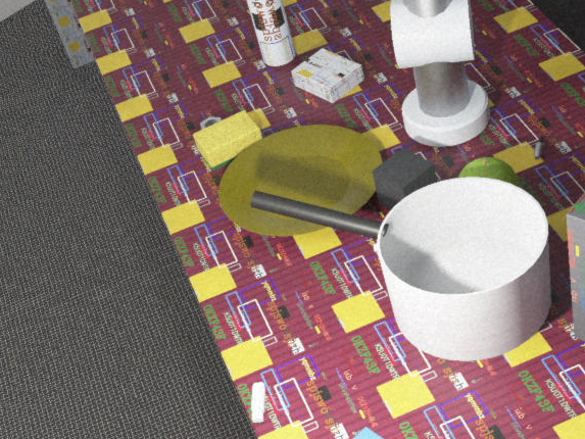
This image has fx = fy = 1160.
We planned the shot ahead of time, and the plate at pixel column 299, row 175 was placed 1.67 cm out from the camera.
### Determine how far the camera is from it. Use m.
1.67 cm can't be right. It looks like about 1.67 metres.

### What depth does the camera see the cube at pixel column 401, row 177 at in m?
Approximately 1.53 metres

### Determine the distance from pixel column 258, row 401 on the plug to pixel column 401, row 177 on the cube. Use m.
Approximately 0.37 metres

